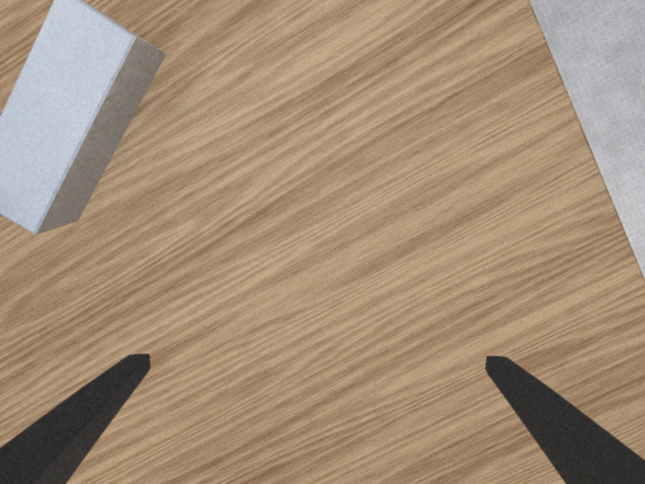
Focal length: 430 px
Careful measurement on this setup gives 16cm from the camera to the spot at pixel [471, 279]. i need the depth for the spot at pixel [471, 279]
16cm.

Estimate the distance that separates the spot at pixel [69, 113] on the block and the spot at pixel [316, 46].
Around 7.9cm.

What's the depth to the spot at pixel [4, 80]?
Around 14.4cm.

